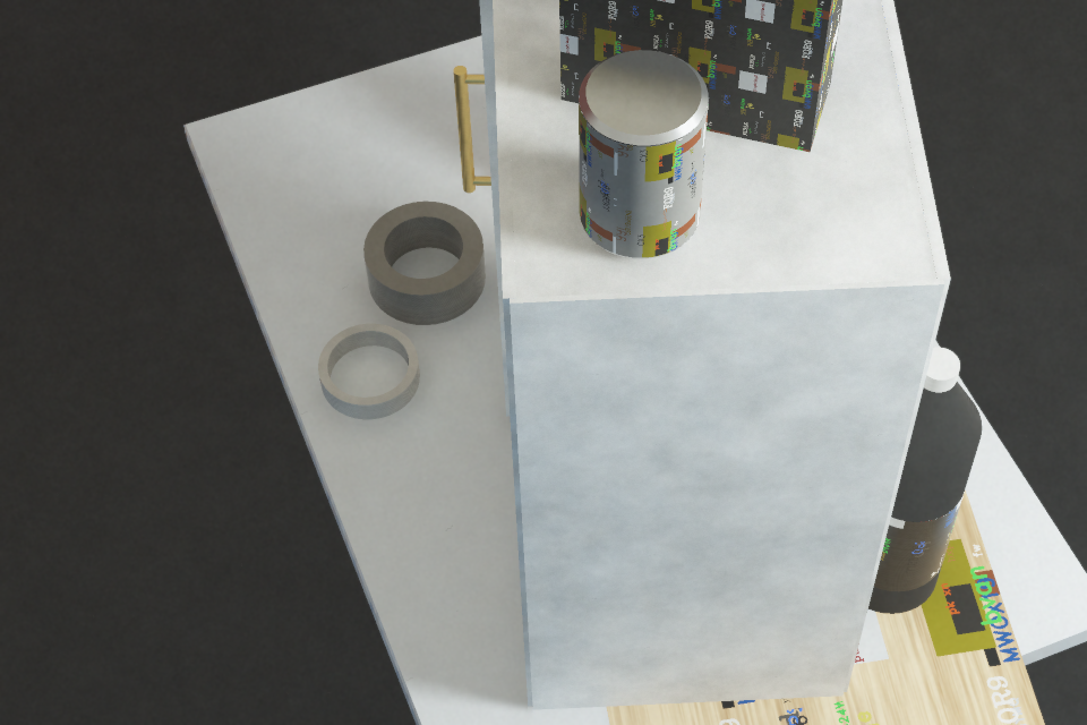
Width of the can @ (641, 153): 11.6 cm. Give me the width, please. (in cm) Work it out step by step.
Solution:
True size = 11.6 cm (given)
There's nothing to calculate: the width is 11.6 cm.
